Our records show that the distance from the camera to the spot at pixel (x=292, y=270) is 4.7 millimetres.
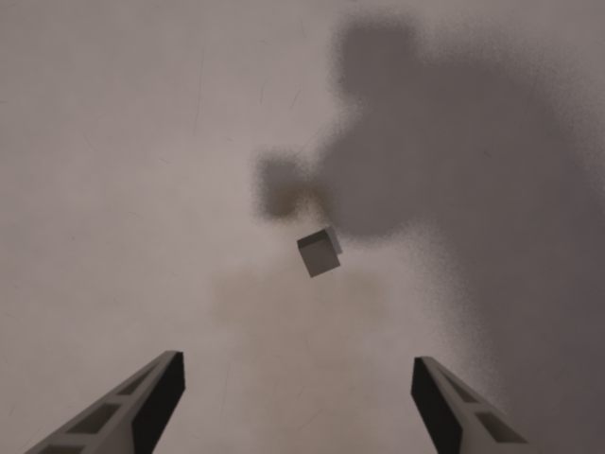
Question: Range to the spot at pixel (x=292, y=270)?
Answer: I think there's been a mix-up: it looks like 275 millimetres, not 4.7 millimetres.

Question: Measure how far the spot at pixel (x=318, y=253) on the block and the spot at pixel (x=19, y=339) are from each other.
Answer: 269 millimetres.

